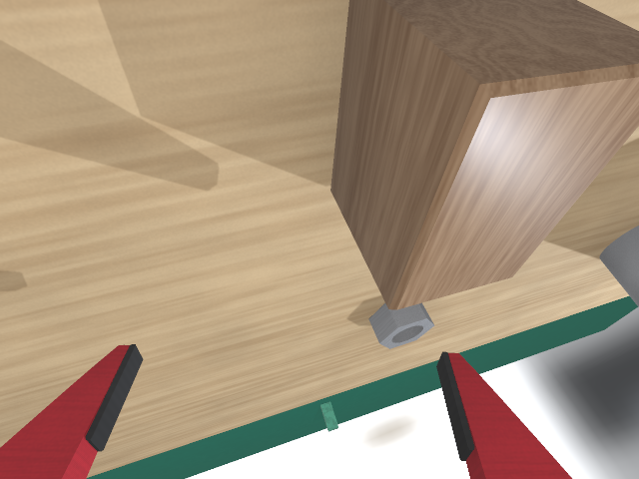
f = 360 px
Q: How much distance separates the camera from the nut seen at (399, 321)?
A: approximately 209 mm
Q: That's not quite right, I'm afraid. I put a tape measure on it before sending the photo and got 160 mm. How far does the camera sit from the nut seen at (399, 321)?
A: 160 mm
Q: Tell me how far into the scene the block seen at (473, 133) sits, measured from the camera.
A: approximately 42 mm
